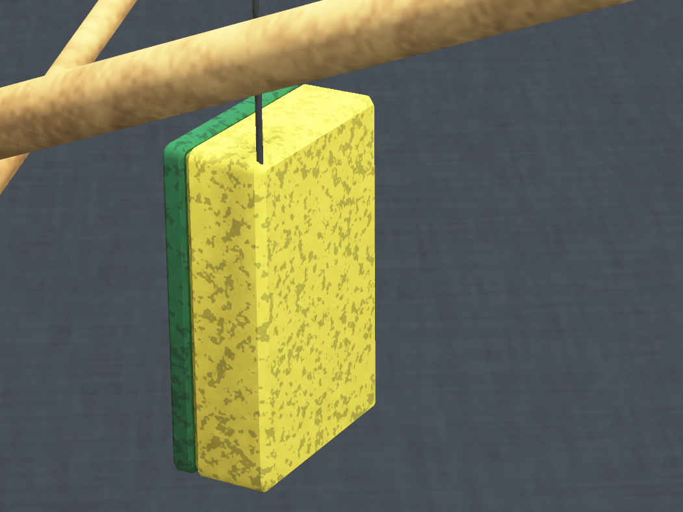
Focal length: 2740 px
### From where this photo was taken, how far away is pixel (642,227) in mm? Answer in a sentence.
The distance from the camera to pixel (642,227) is 1013 millimetres.

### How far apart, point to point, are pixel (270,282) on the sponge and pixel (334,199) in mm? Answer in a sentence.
The 3D distance between pixel (270,282) on the sponge and pixel (334,199) comes to 33 millimetres.

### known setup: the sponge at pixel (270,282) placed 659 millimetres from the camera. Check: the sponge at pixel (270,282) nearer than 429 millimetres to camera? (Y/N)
N.

